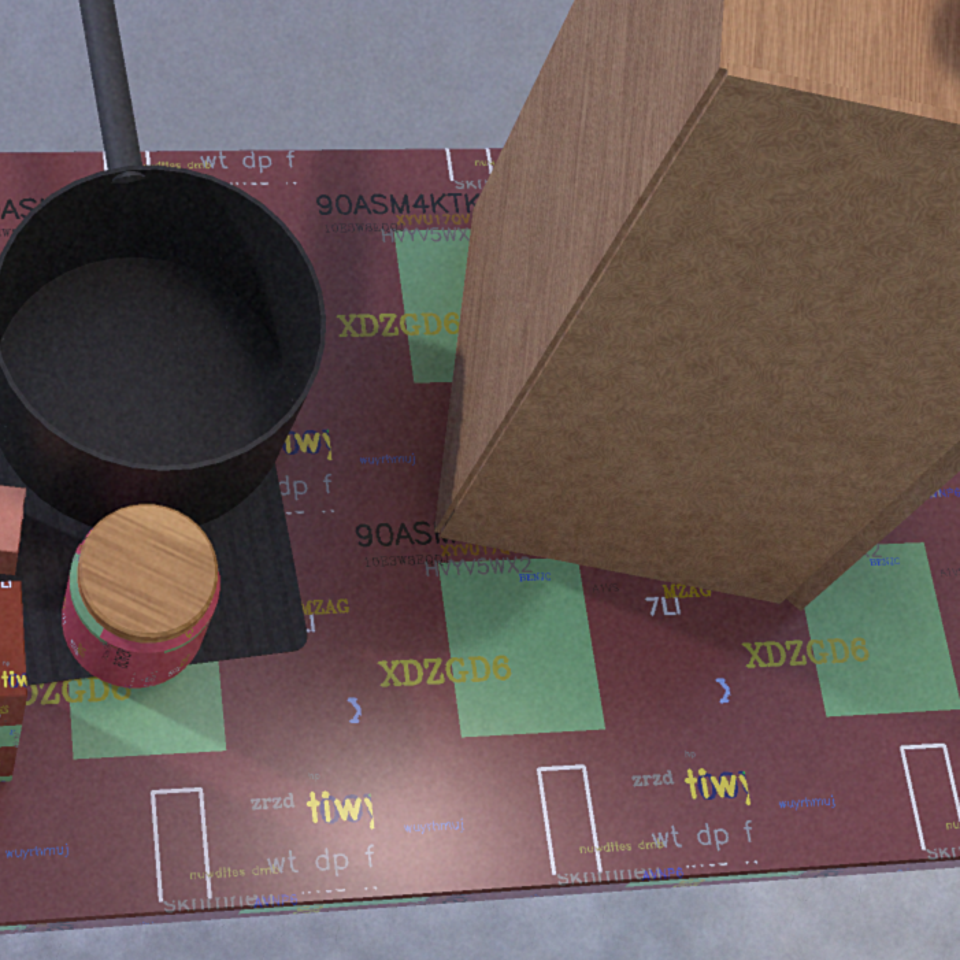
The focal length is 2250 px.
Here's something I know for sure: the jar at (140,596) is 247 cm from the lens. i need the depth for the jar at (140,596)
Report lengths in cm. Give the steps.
Distance ≈ 247.0 cm, as given
No estimate is needed, so the answer is 247.0 cm.
